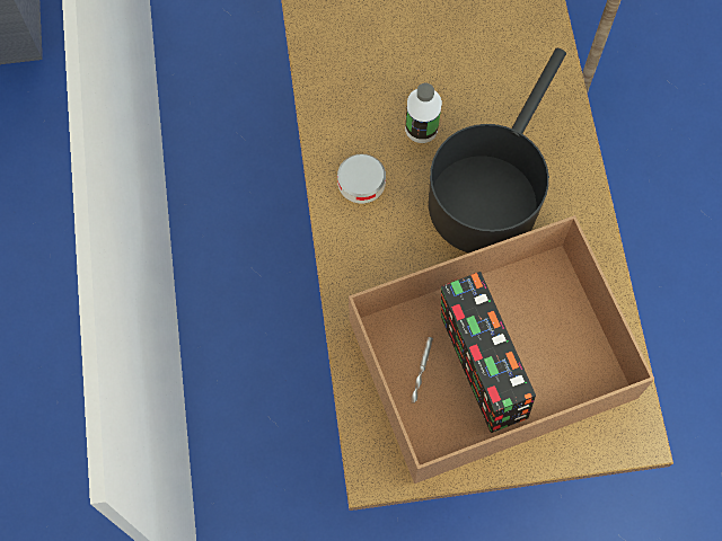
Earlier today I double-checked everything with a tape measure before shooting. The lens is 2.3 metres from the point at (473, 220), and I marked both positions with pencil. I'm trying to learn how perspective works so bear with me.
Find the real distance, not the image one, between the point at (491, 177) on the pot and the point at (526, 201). 0.08 metres.
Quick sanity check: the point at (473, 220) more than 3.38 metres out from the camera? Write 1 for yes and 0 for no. 0
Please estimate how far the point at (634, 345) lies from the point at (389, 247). 0.5 metres.
